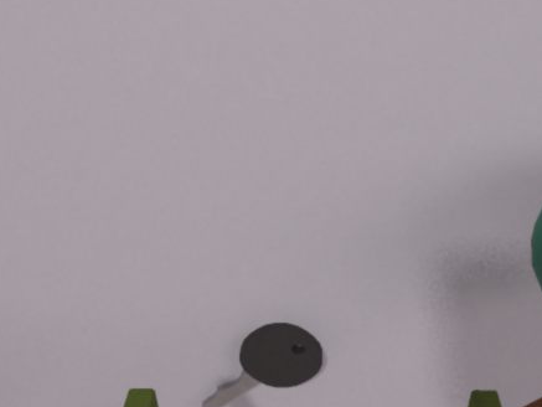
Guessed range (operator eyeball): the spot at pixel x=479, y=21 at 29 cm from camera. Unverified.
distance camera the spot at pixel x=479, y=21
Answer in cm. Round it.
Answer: ~13 cm.
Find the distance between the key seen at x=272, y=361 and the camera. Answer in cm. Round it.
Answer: ~19 cm.
